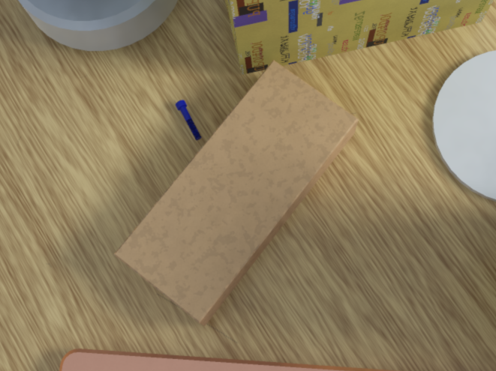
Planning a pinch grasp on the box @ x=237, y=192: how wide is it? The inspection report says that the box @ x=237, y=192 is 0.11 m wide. 0.11 m
